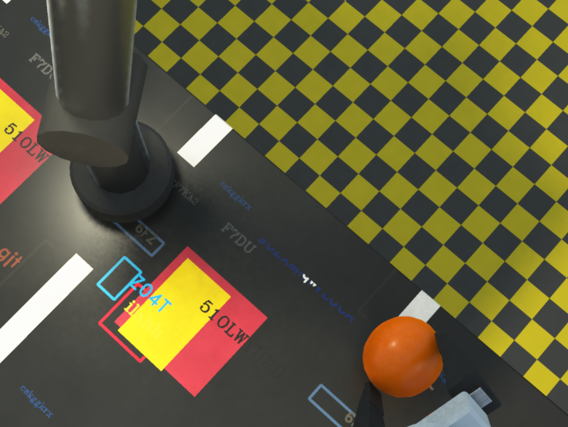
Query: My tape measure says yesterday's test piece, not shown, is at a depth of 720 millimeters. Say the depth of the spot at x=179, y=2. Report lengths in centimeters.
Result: 202.7 centimeters
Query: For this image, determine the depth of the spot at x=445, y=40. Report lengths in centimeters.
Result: 200.6 centimeters
